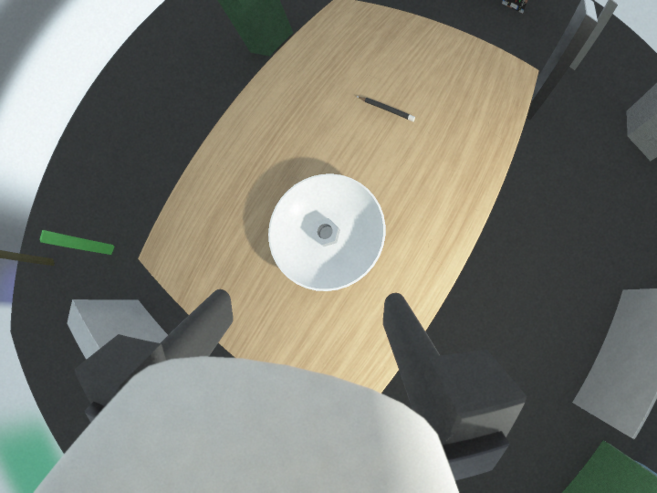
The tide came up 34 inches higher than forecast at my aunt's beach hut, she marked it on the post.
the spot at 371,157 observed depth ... 17.6 inches
